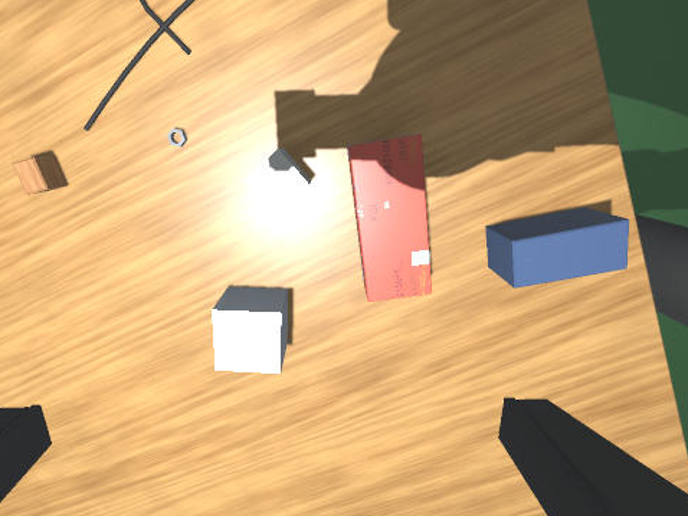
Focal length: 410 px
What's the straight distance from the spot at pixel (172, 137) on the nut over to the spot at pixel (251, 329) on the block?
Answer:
~169mm.
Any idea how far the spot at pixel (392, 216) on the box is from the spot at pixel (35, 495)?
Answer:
~517mm.
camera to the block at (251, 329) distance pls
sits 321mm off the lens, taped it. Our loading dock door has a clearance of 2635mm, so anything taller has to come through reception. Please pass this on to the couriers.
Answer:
321mm.
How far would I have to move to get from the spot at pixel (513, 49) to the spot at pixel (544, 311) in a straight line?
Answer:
~216mm.
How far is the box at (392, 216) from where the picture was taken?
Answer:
~311mm.
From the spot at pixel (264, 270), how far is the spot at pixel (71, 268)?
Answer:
~180mm.
